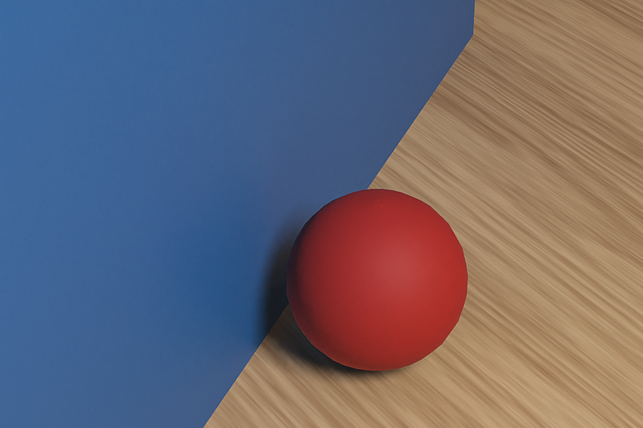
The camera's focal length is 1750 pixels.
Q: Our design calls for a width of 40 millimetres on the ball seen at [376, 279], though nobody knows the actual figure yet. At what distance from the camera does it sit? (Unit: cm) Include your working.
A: Physical span: about 4.8 cm
Opposite edges: (286, 279), (467, 279)
Span in pixels = 467 - 286 = 181 px
Depth = focal length * physical span / span in pixels = 1750 * 4.8 / 181 = 46.4 cm
